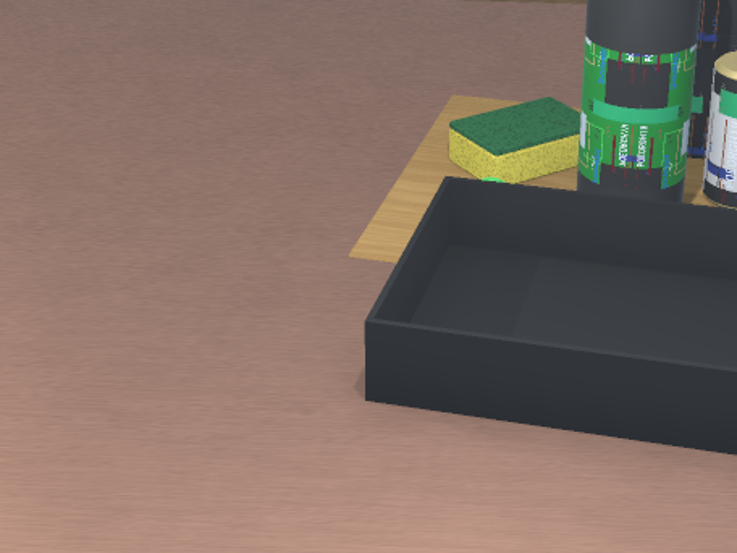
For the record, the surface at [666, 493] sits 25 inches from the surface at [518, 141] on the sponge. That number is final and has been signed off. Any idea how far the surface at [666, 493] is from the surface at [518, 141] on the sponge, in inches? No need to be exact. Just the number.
25
